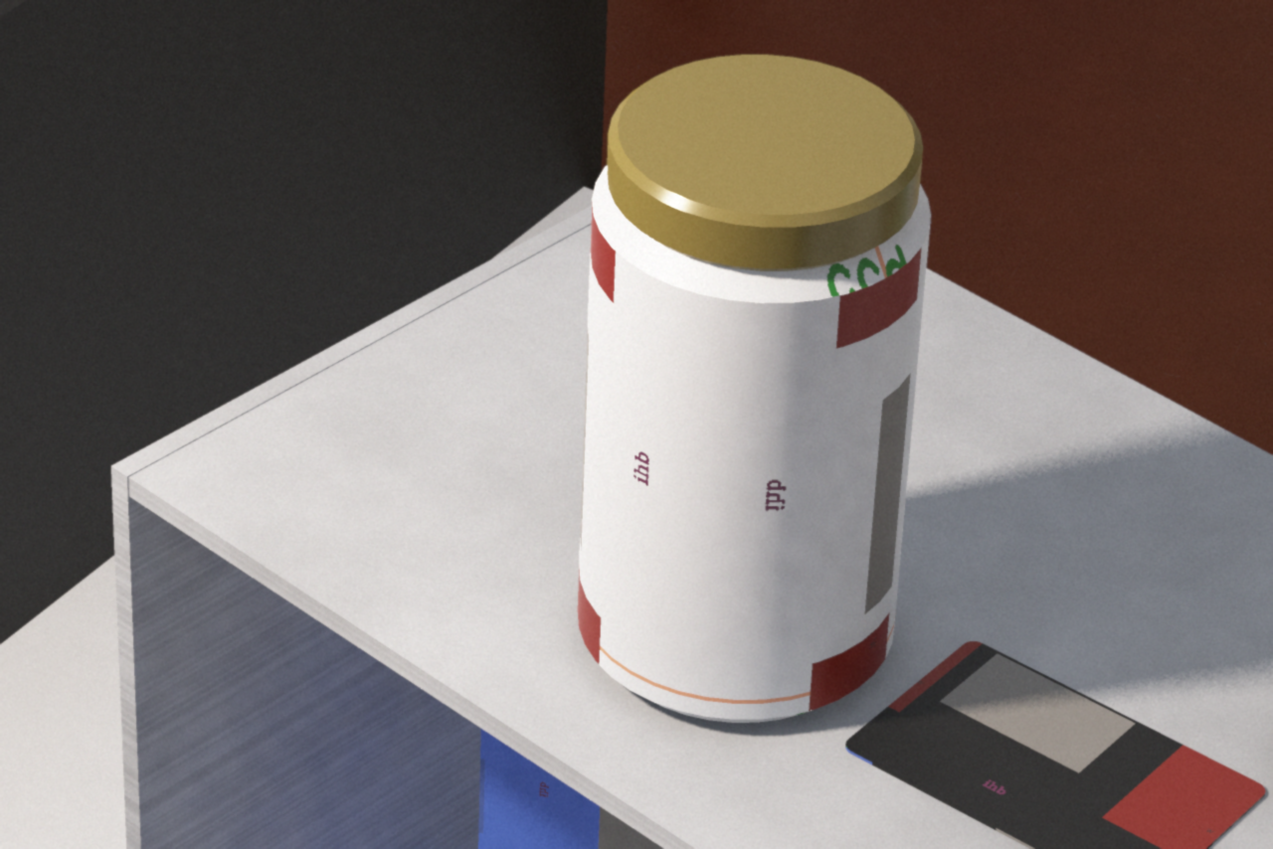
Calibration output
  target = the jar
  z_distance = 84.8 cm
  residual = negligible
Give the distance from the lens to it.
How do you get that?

Distance = 84.8 cm, as given
So the depth is 84.8 cm.
